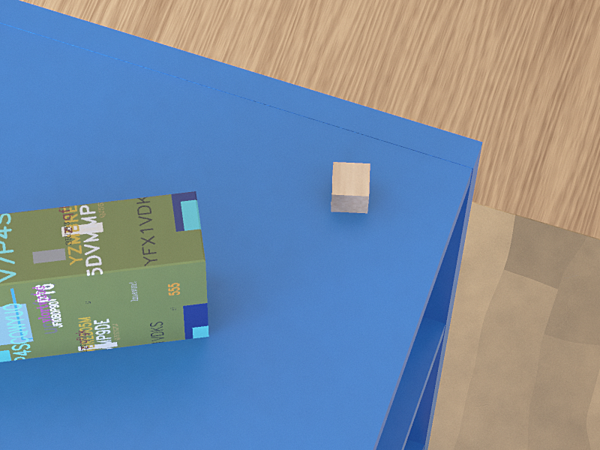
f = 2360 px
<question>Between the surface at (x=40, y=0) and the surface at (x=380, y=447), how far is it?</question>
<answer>Between the surface at (x=380, y=447) and the surface at (x=40, y=0), the distance is 56.5 in.</answer>
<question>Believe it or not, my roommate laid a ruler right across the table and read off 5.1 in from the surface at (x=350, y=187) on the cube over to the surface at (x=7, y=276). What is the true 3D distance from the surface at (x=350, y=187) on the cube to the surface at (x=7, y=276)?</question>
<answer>A straight line from the surface at (x=350, y=187) on the cube to the surface at (x=7, y=276) would be 5.1 in long.</answer>
